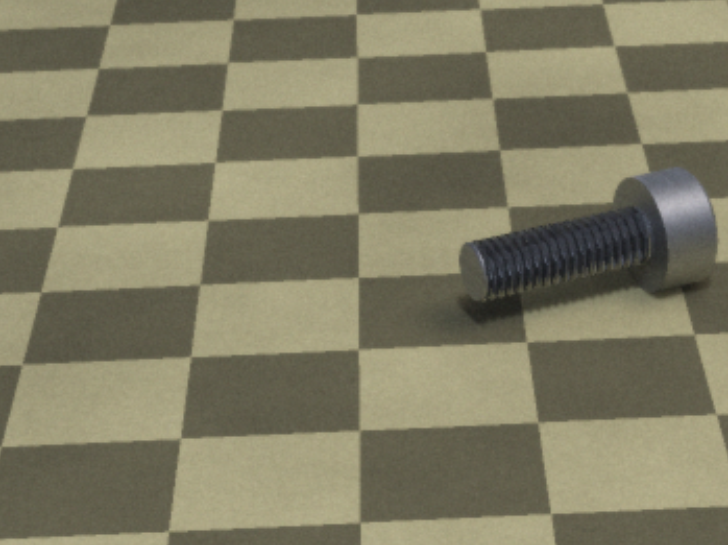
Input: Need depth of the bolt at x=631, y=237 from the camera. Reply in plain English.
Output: About 32.3cm from the camera.
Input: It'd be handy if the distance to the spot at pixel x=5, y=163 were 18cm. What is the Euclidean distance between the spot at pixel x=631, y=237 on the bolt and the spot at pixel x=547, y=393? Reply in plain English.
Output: I'd say 2.9cm.
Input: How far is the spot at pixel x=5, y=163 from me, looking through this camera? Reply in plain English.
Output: Roughly 37.9cm from the viewpoint.
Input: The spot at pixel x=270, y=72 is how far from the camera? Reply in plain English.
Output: Maybe 40.9cm.
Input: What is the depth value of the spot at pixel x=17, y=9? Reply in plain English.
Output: The depth is 44.3cm.
